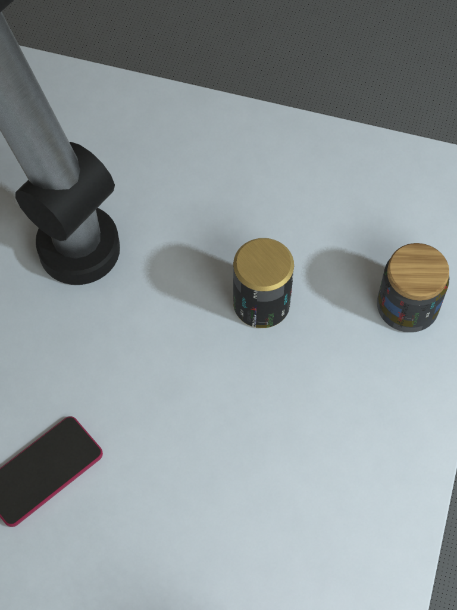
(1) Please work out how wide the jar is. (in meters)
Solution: ~0.08 metres
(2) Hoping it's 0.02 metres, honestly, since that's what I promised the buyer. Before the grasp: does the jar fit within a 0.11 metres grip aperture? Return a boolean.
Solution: true
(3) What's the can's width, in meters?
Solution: ~0.07 metres
